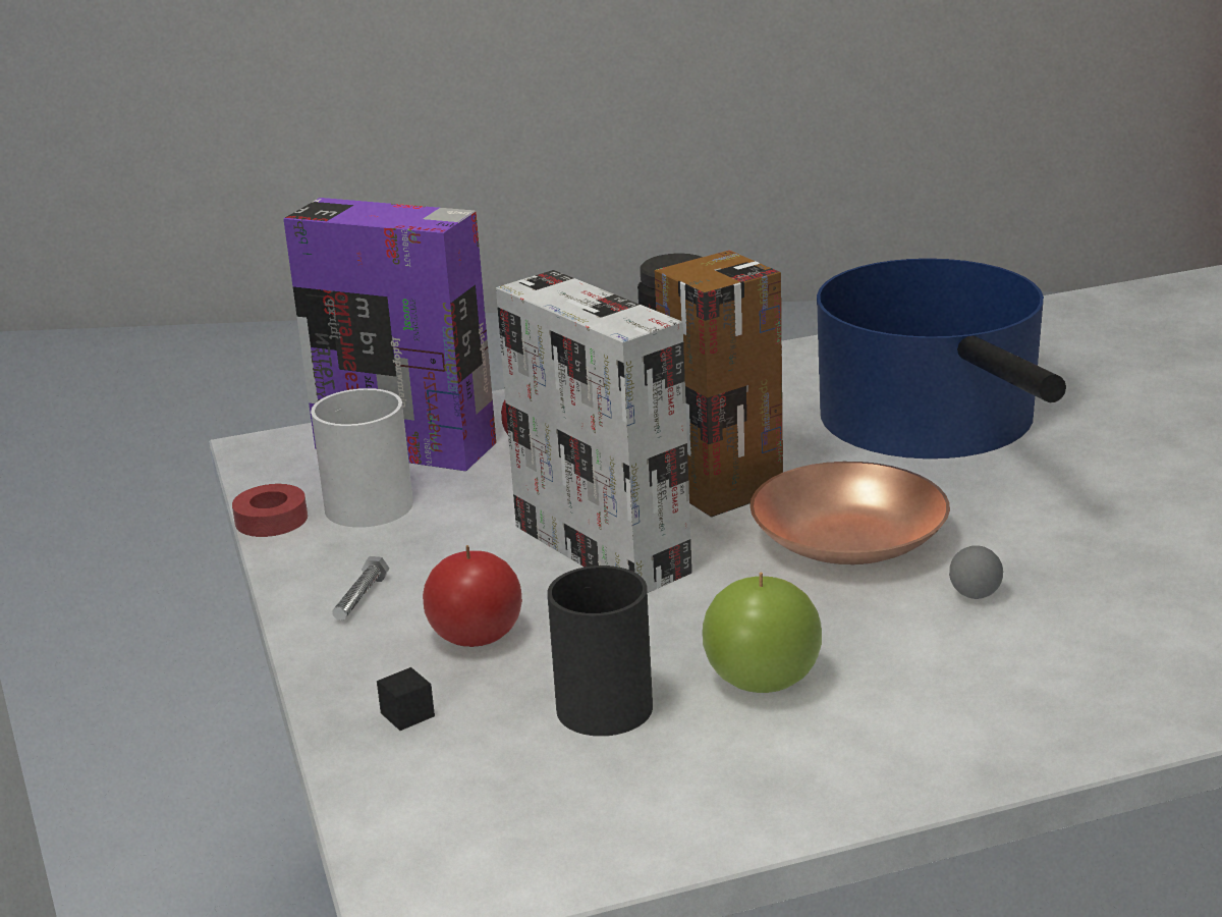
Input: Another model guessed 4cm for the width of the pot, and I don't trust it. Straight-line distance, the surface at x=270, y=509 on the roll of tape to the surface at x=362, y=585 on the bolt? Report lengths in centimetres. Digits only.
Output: 16
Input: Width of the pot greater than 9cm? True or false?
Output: true
